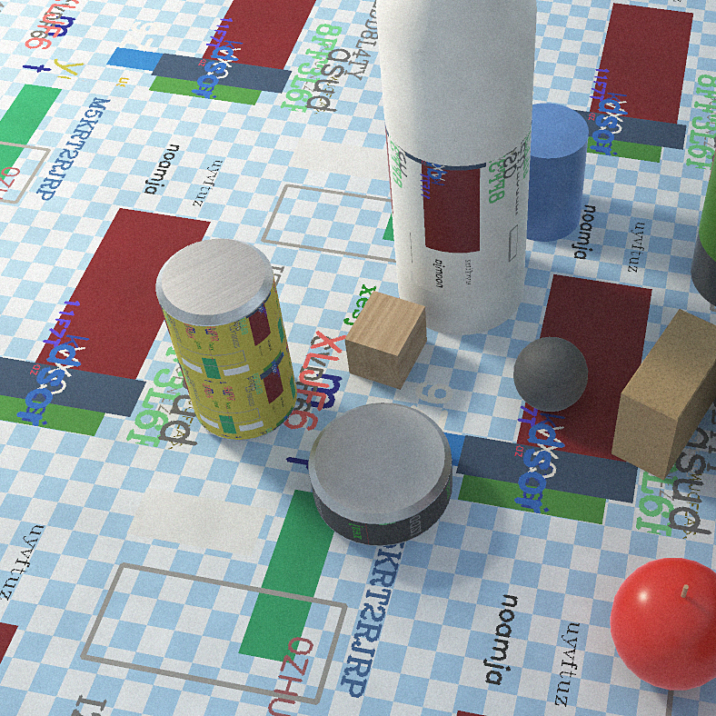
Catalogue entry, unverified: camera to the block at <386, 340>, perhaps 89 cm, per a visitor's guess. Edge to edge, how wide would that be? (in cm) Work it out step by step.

Depth ≈ 76.8 cm
Endpoints: (352, 328), (421, 351)
Size in pixels = √((421 − 352)² + (351 − 328)²) = 73 px
Focal length ≈ 1190 px
Real size = depth × size in pixels / focal length = 76.8 × 73 / 1190 = 4.7 cm
